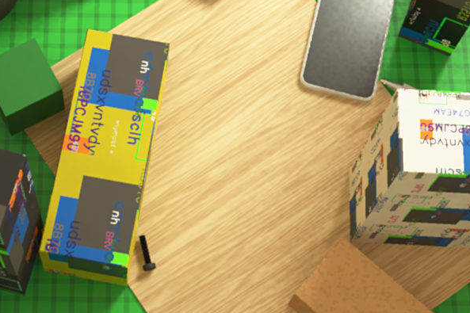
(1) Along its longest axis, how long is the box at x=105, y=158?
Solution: 210 millimeters
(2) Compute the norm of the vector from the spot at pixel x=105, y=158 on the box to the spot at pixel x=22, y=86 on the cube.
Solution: 105 millimeters
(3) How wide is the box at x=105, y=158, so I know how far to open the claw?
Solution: 75 millimeters
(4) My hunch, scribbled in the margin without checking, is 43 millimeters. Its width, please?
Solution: 75 millimeters
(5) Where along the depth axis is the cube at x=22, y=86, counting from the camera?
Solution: 1092 millimeters
